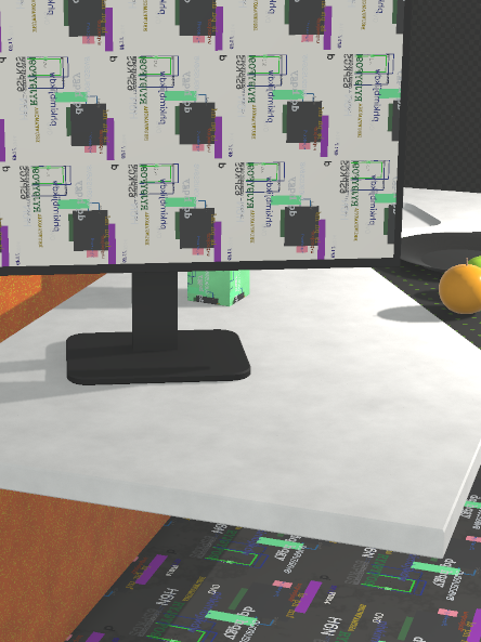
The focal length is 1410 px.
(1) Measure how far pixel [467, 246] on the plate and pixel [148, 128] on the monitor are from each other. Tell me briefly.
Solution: Around 77 centimeters, point to point.
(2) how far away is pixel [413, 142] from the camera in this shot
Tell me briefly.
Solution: Pixel [413, 142] sits about 537 centimeters away.
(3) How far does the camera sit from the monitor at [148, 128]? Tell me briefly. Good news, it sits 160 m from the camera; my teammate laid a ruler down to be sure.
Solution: That 160 m doesn't fit this picture. I'd estimate 164 centimeters.
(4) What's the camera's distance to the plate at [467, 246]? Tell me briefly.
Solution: About 225 centimeters from the camera.
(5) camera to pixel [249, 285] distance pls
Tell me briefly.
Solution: I'd say 200 centimeters.
